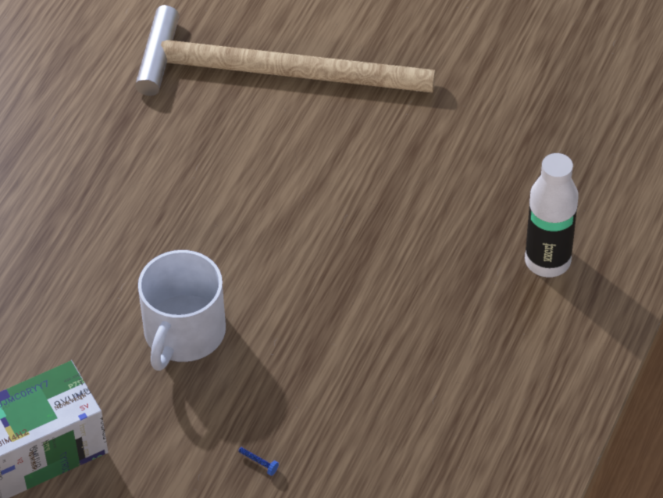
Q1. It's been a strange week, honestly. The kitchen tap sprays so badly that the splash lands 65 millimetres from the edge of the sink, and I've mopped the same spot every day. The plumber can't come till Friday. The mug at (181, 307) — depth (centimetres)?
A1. 237 cm

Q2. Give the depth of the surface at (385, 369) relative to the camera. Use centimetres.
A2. 233 cm

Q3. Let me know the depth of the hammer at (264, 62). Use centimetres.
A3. 255 cm

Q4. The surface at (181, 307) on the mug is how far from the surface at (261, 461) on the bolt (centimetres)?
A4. 21 cm

